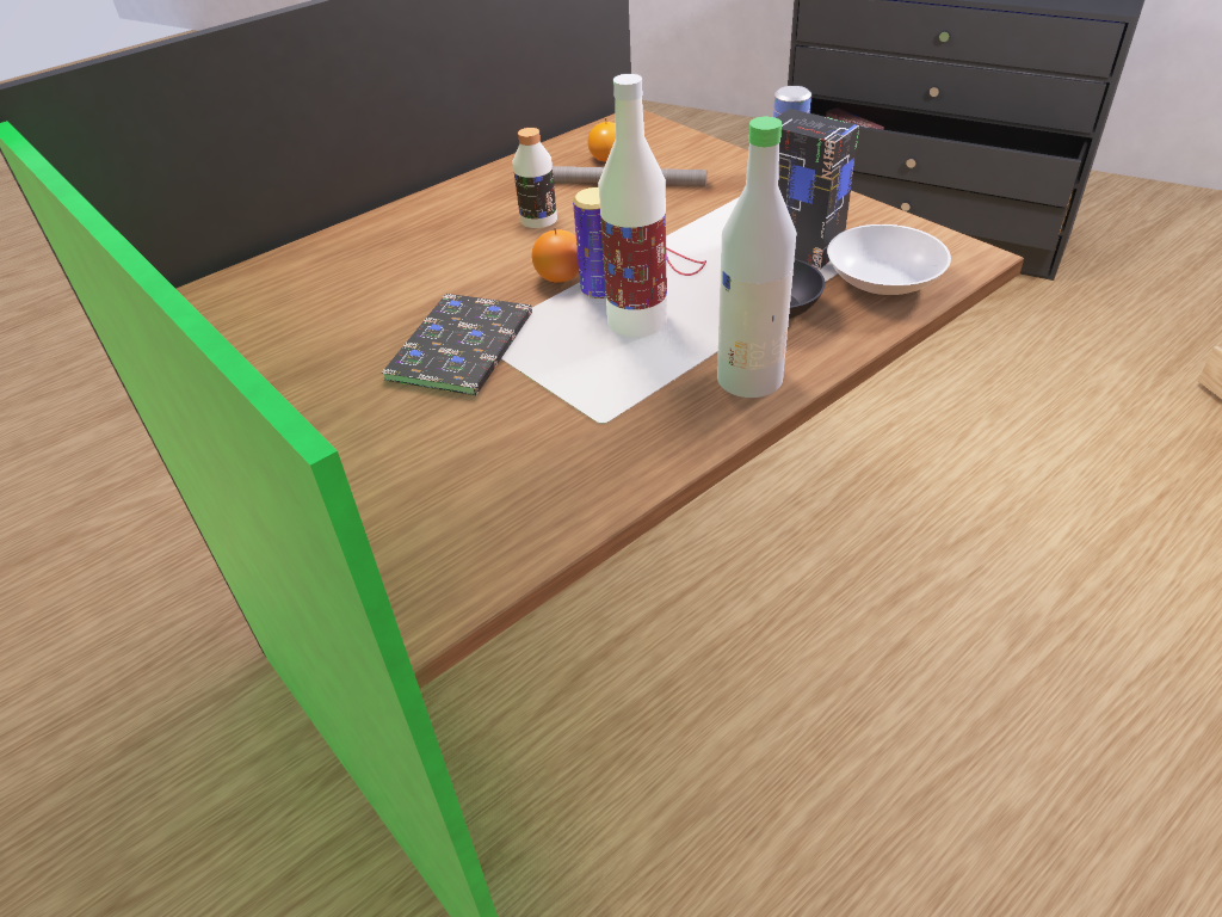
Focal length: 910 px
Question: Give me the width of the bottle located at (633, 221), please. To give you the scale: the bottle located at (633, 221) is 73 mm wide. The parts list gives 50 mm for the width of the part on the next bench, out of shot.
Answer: 73 mm

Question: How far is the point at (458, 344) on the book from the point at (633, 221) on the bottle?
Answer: 265 mm

